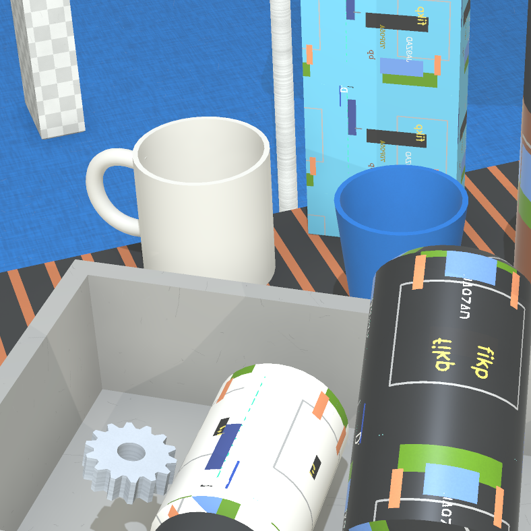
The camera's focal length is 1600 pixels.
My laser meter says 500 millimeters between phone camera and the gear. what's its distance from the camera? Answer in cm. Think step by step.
Depth ≈ 50.0 cm, as given
So the depth is 50.0 cm.
